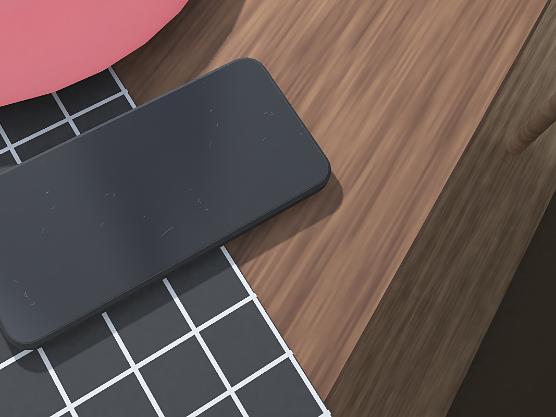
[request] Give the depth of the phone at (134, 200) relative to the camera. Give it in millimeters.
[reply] 275 mm
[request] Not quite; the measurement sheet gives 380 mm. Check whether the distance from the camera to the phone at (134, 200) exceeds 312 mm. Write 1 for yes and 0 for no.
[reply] 1
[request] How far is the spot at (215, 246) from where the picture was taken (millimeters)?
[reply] 378 mm
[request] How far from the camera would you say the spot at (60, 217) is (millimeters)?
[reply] 372 mm
